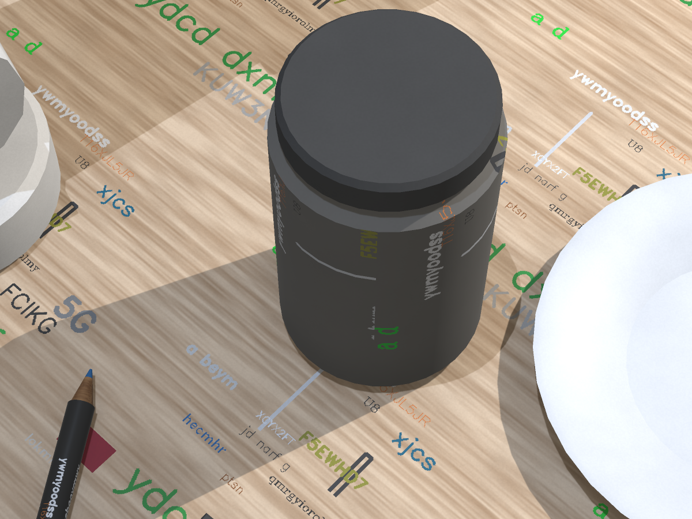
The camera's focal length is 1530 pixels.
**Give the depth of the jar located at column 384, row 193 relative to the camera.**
The depth is 47 centimeters.

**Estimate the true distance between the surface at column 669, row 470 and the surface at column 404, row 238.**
Roughly 14.8 centimeters.

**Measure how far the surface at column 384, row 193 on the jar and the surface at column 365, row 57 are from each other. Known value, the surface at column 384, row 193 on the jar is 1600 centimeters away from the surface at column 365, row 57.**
I think there's been a mix-up: it looks like 5.1 centimeters, not 1600 centimeters.

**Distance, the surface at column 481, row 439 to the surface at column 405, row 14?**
Somewhere around 16.7 centimeters.

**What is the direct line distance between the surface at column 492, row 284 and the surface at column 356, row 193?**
Around 14.9 centimeters.

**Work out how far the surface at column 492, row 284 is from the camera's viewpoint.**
60.8 centimeters.

